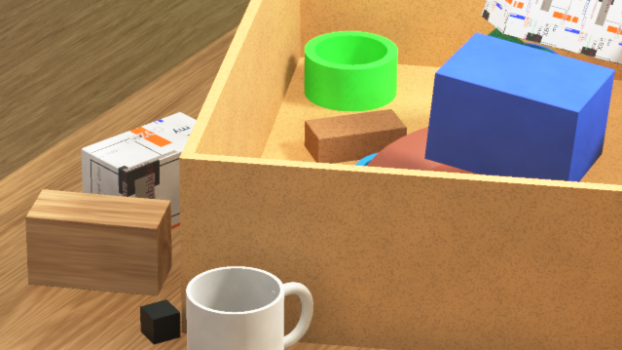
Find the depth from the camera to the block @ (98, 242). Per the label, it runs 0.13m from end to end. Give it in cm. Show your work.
Physical span = 13.0 cm (your figure)
Endpoints: (27, 236), (170, 248)
Apparent span = √((170 - 27)² + (248 - 236)²) = 144 px
Focal length ≈ 2630 px
Depth = focal length × physical span / apparent span = 2630 × 13.0 / 144 = 237.4 cm
